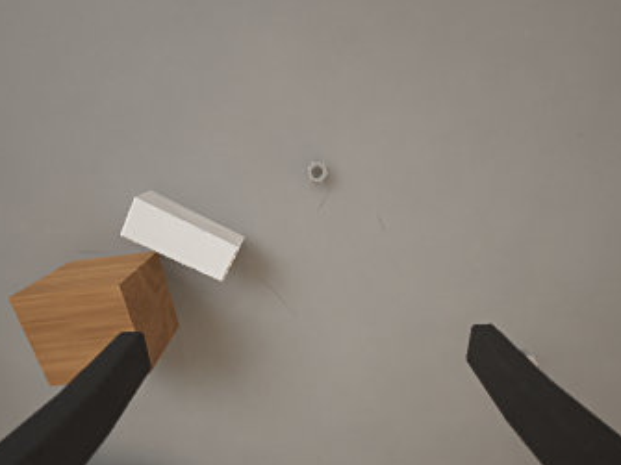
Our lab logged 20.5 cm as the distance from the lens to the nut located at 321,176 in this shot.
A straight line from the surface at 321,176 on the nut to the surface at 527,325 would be 16.9 cm long.
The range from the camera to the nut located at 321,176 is 20.5 cm.
